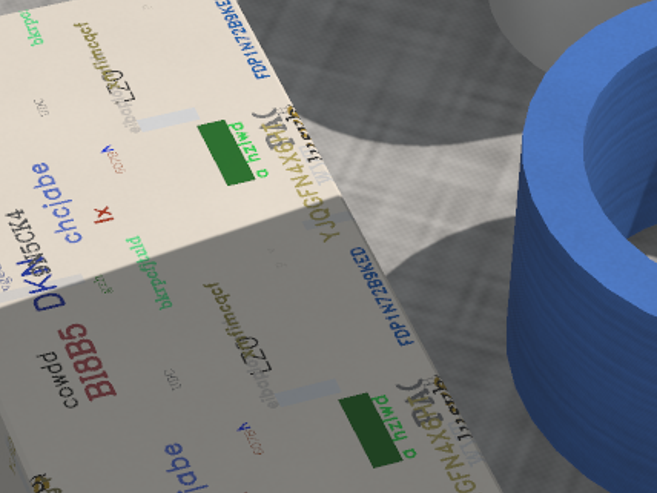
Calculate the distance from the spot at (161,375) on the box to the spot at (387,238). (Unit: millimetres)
Close to 138 millimeters.
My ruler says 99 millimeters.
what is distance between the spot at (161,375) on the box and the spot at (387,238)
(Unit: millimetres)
The answer is 99 millimeters.
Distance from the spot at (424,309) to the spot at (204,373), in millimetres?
I get 88 millimeters.
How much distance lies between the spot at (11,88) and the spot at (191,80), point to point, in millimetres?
I get 22 millimeters.
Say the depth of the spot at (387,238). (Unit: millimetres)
The depth is 582 millimeters.
